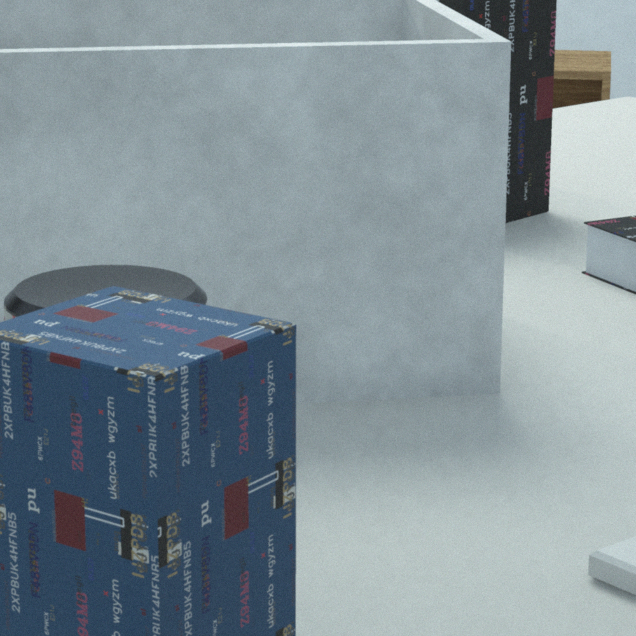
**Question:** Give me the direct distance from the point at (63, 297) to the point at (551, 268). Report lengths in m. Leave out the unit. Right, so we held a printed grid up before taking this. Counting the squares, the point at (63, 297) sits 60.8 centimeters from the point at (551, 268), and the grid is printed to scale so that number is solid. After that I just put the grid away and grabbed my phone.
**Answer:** 0.608

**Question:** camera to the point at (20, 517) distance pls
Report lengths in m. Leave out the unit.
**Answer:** 0.694

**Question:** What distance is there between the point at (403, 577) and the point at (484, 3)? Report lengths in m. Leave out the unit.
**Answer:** 0.661

